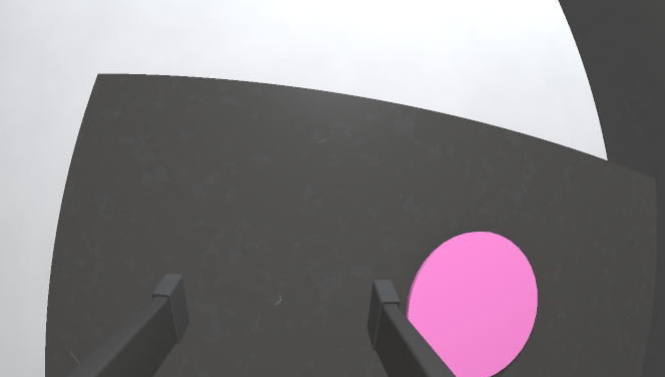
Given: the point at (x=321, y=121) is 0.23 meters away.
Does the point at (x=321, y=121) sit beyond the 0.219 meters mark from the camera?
Yes.
